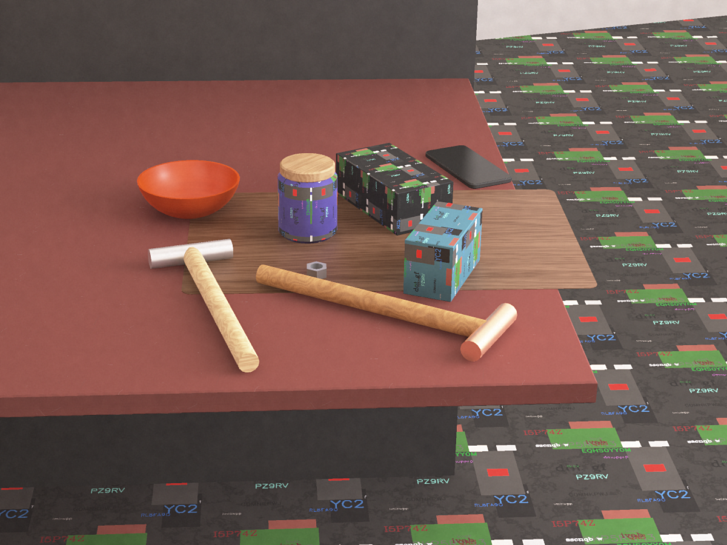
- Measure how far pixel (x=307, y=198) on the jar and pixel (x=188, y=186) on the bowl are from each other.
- 25 cm.
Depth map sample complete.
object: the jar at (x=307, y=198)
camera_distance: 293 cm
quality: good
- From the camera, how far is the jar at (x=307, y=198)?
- 293 cm.
